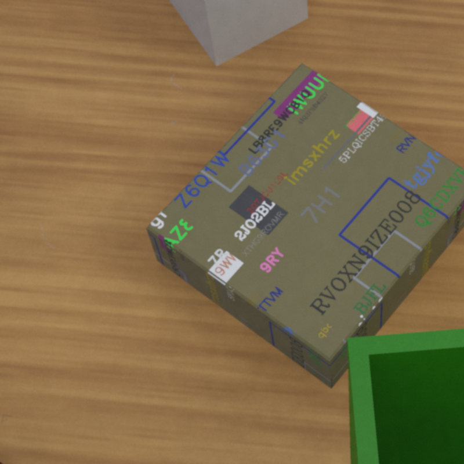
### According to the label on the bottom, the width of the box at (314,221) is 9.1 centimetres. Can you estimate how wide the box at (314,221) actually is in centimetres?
9.1 centimetres

